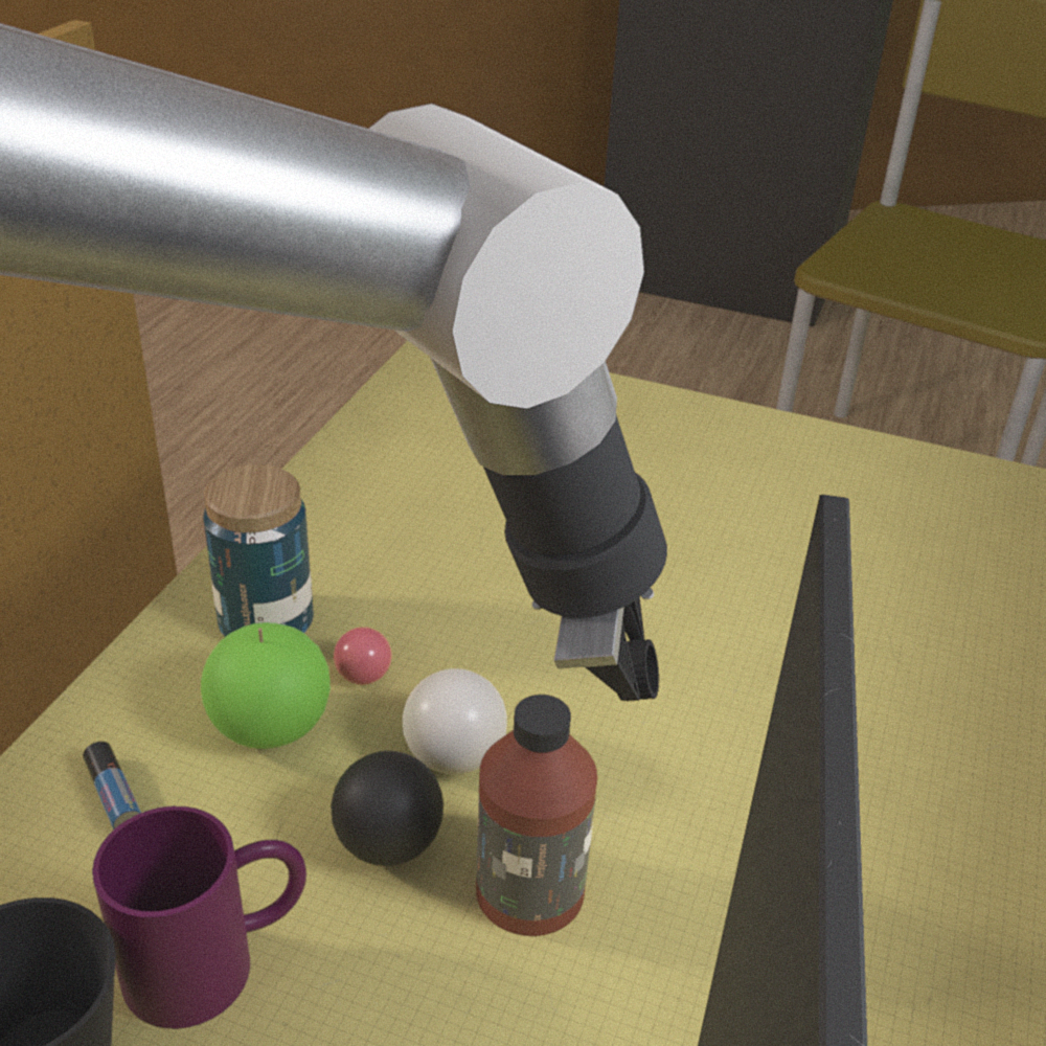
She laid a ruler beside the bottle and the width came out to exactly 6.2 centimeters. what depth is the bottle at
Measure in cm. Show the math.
Actual size = 6.2 cm, as given
Opposite edges: (478, 812), (592, 817)
Size in the image = √((592 − 478)² + (817 − 812)²) = 114 px
Focal length ≈ 1260 px
Distance = focal length × actual size ÷ size in the image = 1260 × 6.2 ÷ 114 = 68.5 cm
